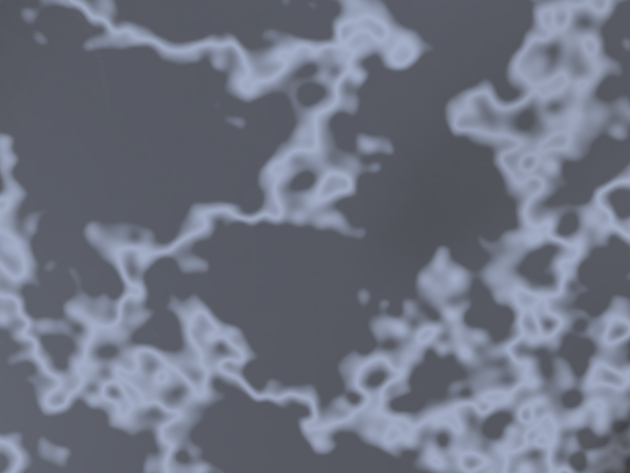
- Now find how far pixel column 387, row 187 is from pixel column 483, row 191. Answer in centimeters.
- 1.5 cm
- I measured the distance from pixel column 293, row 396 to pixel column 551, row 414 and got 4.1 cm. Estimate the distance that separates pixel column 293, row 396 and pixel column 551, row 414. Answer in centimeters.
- 4.1 cm
